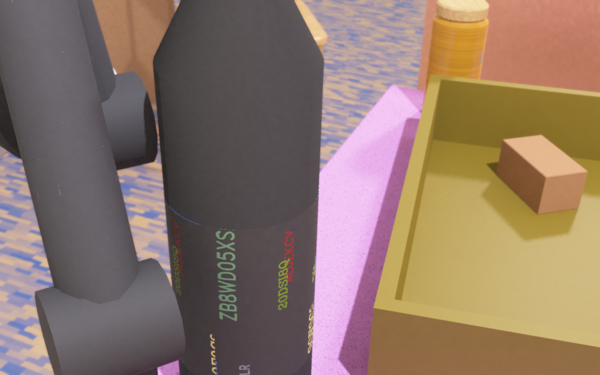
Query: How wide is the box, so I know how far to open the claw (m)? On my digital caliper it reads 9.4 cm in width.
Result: 0.094
